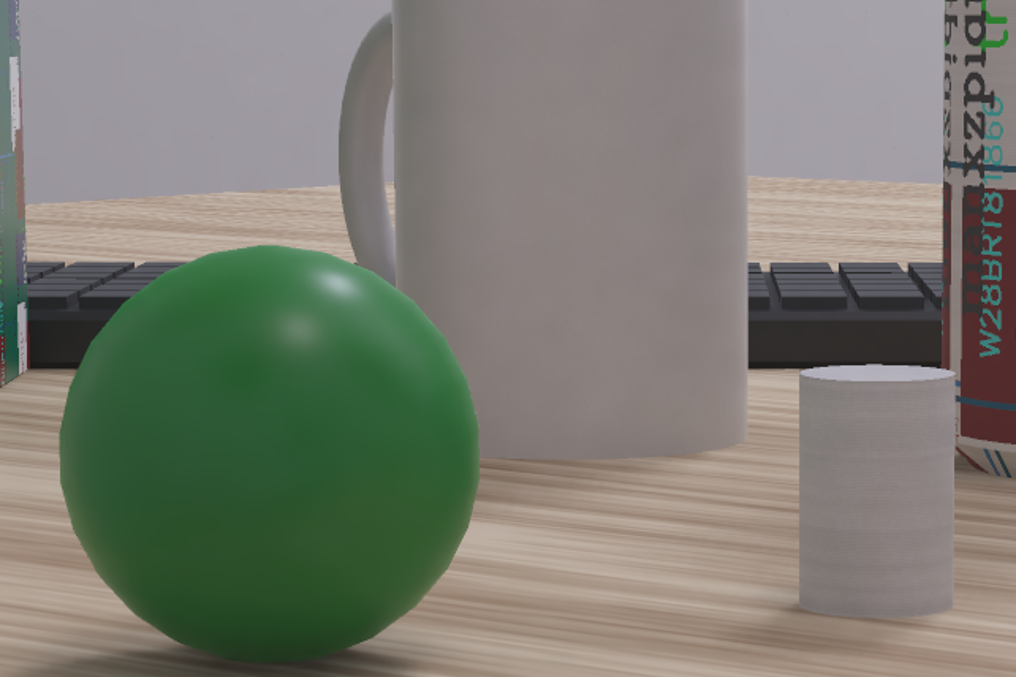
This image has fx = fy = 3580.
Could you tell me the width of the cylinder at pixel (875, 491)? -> 23 mm
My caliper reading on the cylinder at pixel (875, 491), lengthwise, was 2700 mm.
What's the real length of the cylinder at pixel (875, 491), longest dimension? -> I think there's been a mix-up: it looks like 37 mm, not 2700 mm.
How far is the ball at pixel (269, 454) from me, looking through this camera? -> 460 mm
